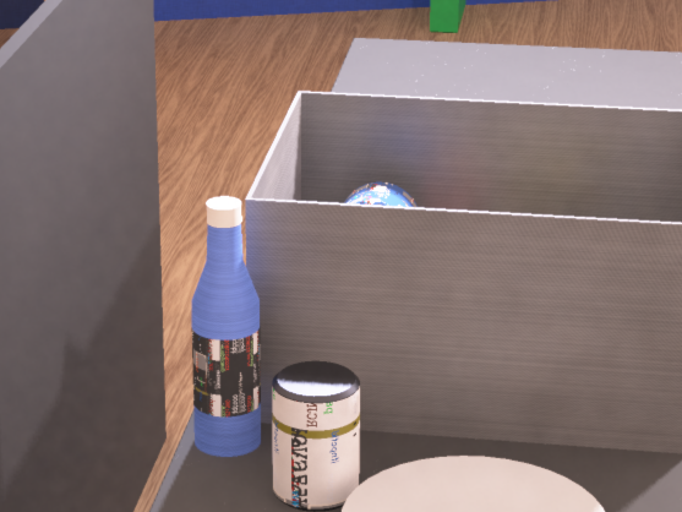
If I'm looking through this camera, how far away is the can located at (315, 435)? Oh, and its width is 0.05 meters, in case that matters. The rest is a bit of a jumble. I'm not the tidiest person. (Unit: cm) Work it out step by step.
True span ≈ 5.0 cm (as stated)
Edge pixels: (273, 436), (359, 436)
Apparent span = 359 - 273 = 86 px
Focal length ≈ 2080 px
Distance from the camera = focal length * true span / apparent span = 2080 * 5.0 / 86 = 120.9 cm
